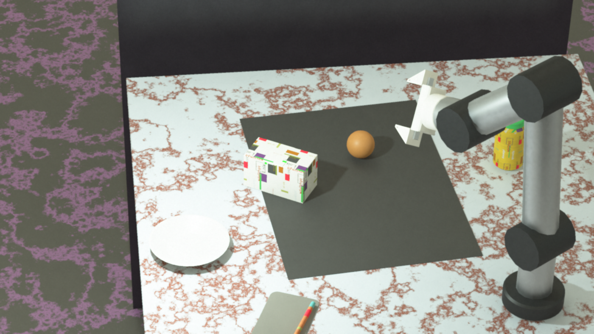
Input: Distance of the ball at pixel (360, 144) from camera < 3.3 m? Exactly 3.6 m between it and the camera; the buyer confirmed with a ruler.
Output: no
